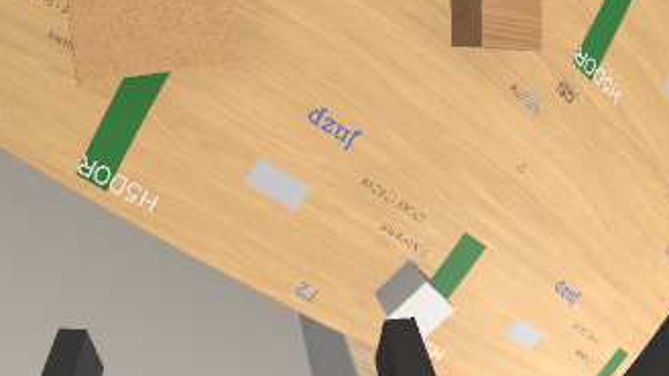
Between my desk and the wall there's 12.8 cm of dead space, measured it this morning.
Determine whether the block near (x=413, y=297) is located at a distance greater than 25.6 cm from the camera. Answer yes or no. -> yes
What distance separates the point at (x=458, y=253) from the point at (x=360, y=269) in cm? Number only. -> 8.5
